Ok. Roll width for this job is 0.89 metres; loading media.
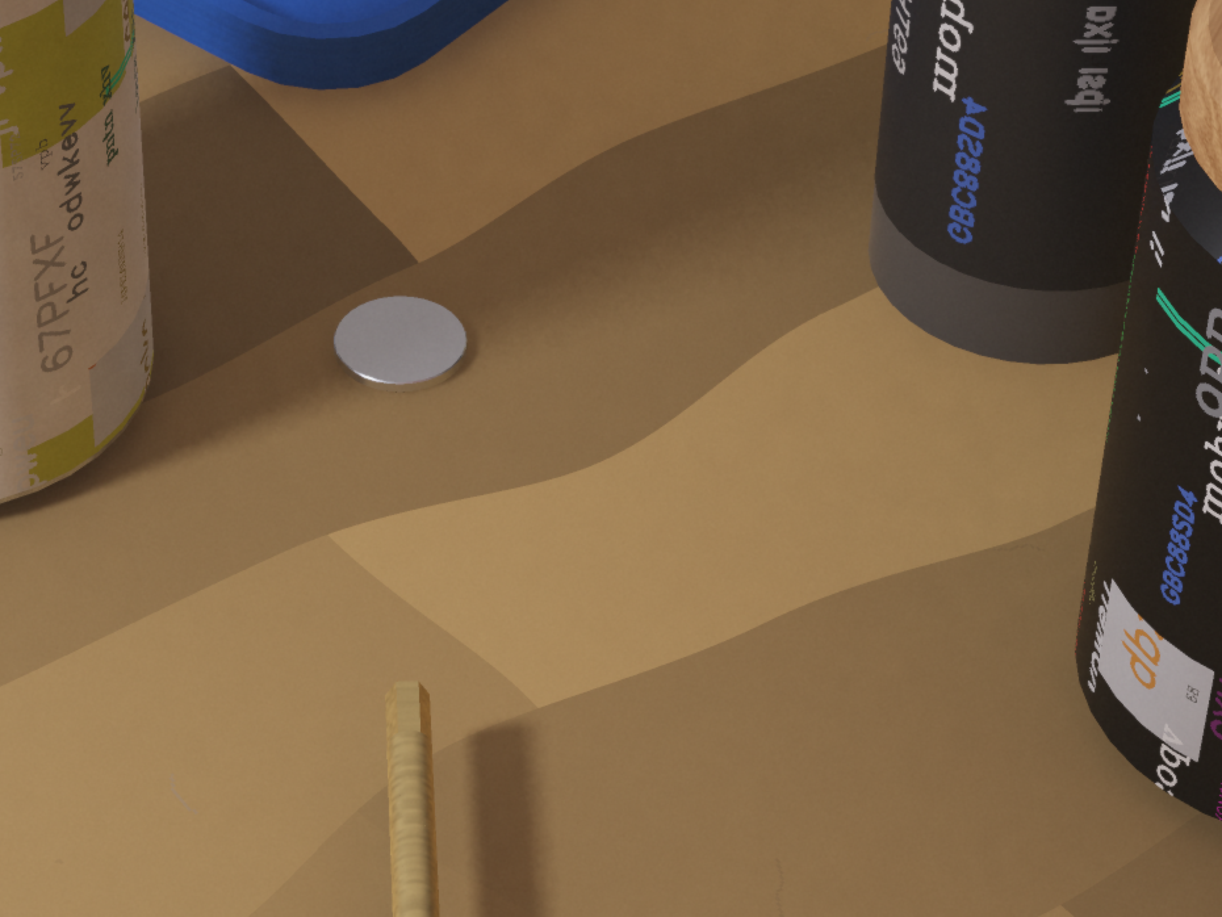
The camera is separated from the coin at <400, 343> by 0.637 metres.
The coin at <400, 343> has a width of 0.02 metres.
